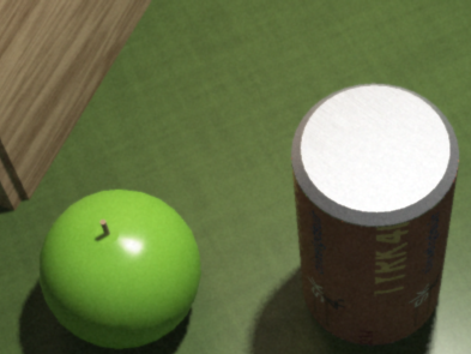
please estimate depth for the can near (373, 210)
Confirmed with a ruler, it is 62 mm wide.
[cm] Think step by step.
True size = 6.2 cm, as given
Edges: (296, 214), (451, 214)
Size in pixels = 451 − 296 = 155 px
Focal length ≈ 1190 px
Distance from the camera = focal length × true size ÷ size in pixels = 1190 × 6.2 ÷ 155 = 47.6 cm
